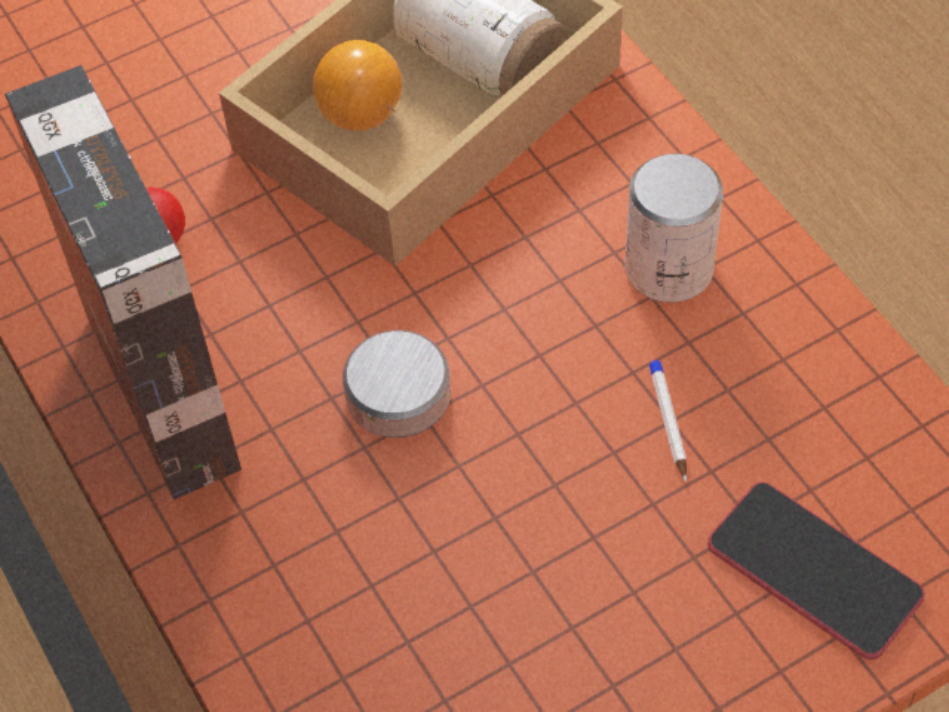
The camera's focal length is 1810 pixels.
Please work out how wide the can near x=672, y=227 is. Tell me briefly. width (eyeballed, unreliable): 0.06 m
The span of the can near x=672, y=227 from edge to edge is 0.07 m.
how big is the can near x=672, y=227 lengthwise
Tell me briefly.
The overall length of the can near x=672, y=227 works out to 0.12 m.
